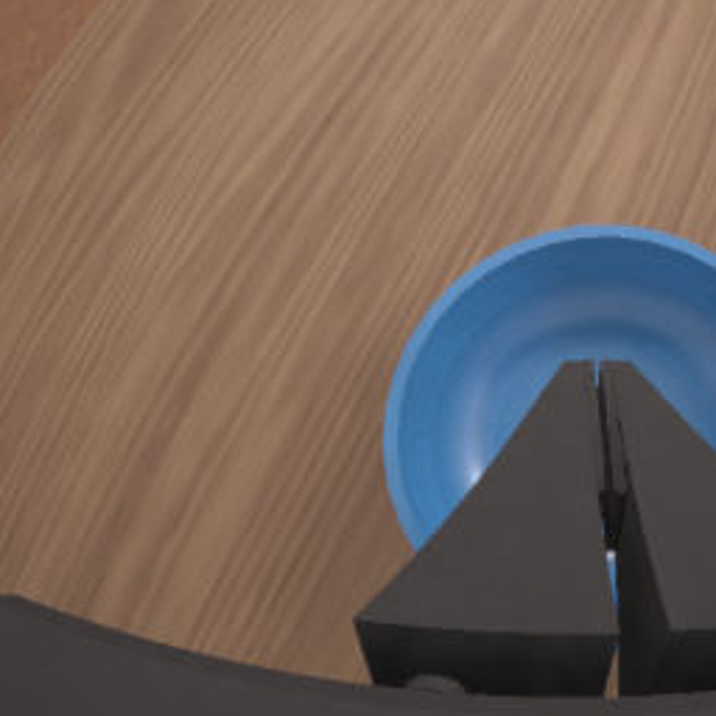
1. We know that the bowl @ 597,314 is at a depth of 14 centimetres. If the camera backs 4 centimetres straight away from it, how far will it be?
18 centimetres
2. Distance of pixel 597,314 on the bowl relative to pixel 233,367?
8.8 centimetres
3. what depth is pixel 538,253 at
13 centimetres
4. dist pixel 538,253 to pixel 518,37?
7.6 centimetres
